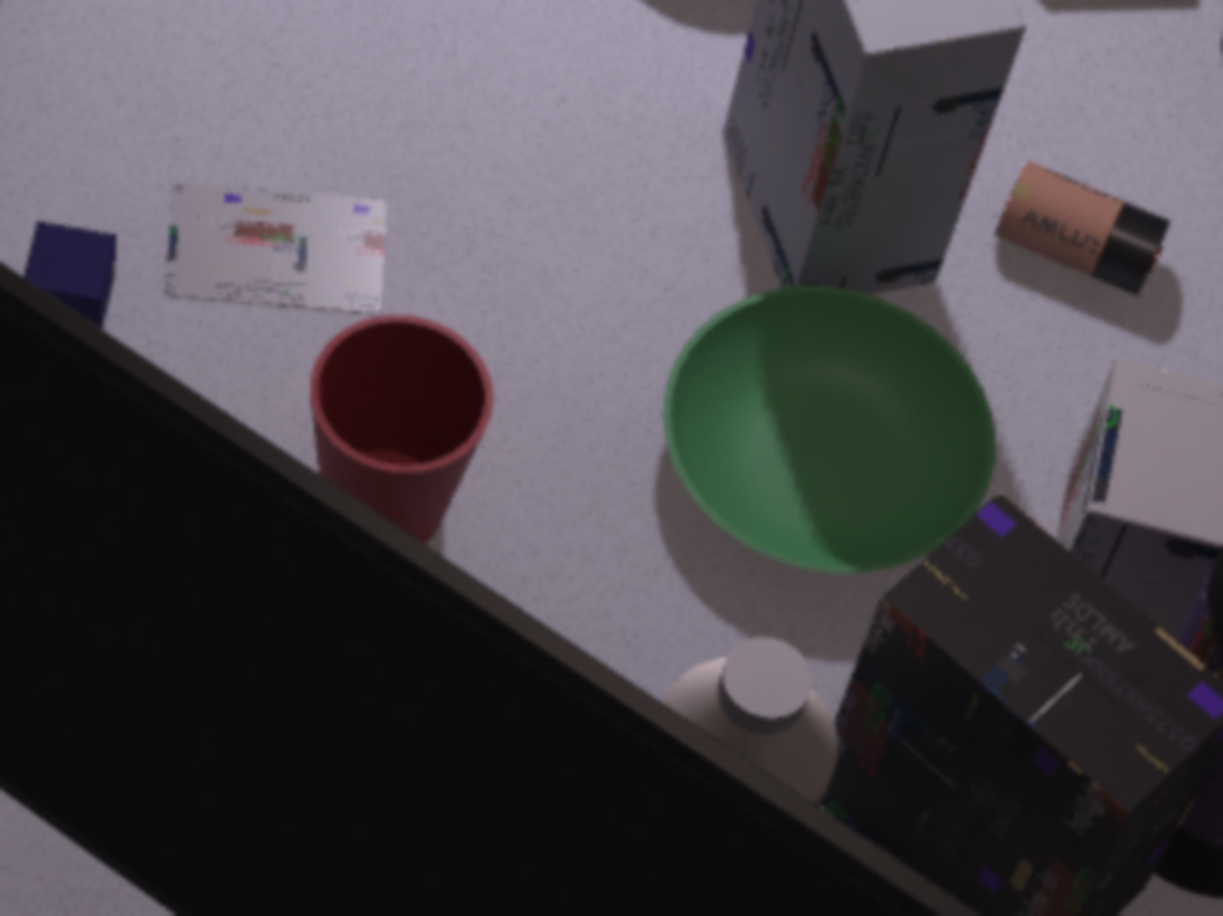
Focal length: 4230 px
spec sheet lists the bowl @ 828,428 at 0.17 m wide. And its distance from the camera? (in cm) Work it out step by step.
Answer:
True size ≈ 17.0 cm (as stated)
Edge pixels: (665, 428), (994, 428)
Apparent size = 994 - 665 = 329 px
Depth = focal length × true size / apparent size = 4230 × 17.0 / 329 = 218.6 cm
